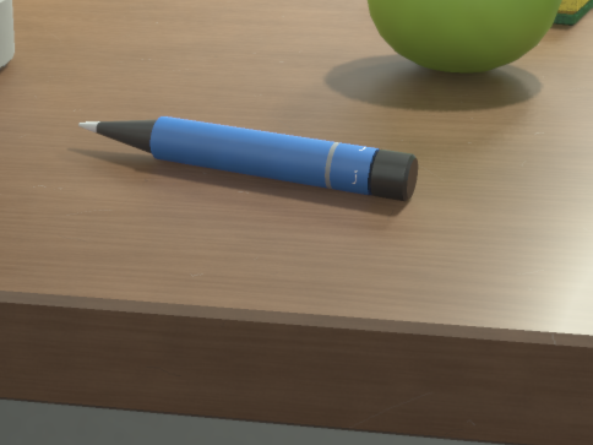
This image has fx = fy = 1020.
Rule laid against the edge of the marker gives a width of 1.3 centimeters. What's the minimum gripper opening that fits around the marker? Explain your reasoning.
Physical span = 1.3 cm, as given
So the width is 1.3 cm.
